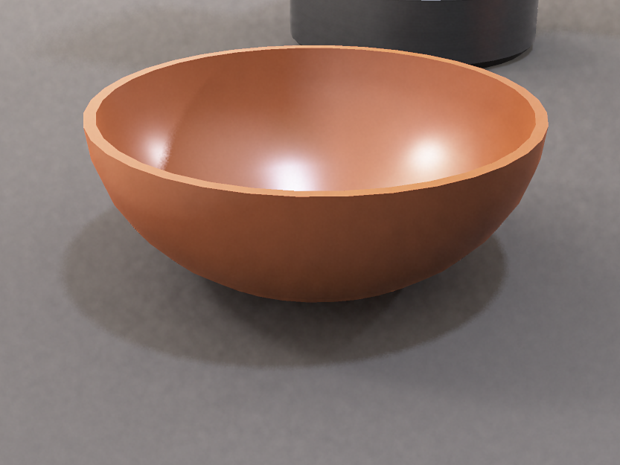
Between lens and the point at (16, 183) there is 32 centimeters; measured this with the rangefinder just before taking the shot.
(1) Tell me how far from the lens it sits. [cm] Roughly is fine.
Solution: 32 centimeters
